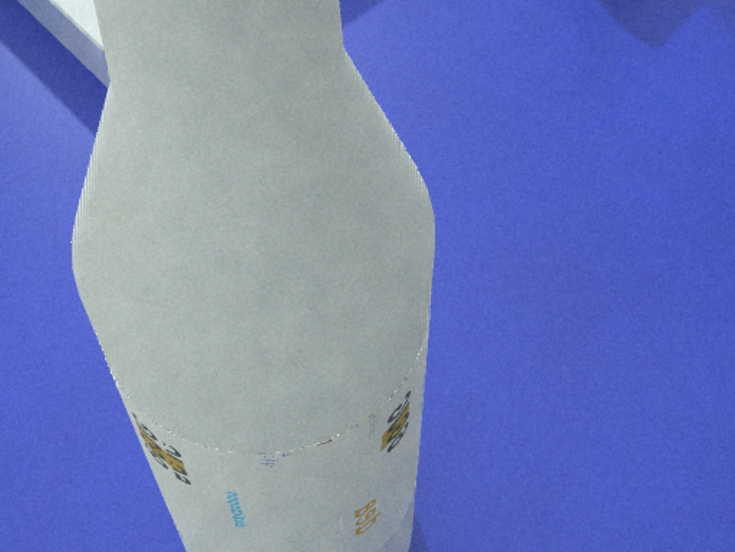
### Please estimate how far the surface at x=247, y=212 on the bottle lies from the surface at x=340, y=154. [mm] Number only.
15

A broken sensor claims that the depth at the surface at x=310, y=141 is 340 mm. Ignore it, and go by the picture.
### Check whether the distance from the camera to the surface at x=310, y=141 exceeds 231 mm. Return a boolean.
false

